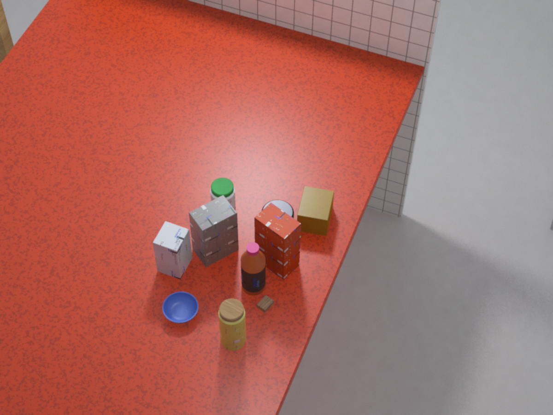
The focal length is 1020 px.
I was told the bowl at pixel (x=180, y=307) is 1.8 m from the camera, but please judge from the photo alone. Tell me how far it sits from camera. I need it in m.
2.5
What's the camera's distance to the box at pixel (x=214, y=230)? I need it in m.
2.5
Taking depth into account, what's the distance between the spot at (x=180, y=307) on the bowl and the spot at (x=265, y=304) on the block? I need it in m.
0.2
